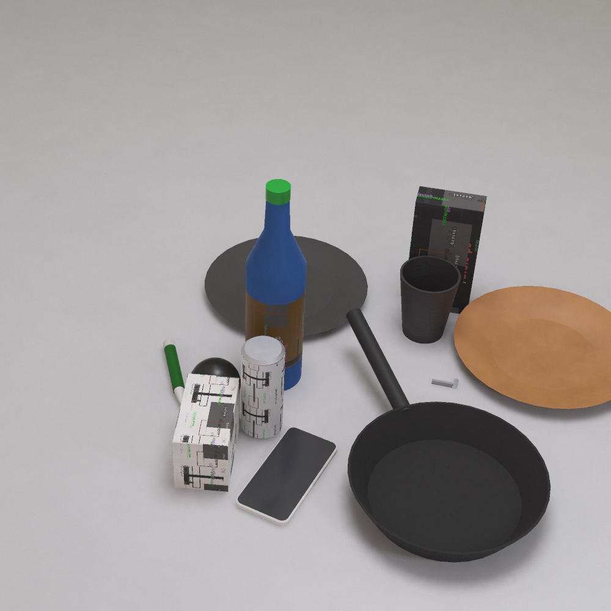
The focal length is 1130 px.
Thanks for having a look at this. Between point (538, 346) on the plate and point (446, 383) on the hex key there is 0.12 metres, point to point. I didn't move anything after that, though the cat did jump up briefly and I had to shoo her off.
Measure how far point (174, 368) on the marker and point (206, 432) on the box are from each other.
0.15 metres.
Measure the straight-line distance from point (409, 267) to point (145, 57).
0.67 metres.
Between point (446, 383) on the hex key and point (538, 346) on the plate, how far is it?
0.12 metres.
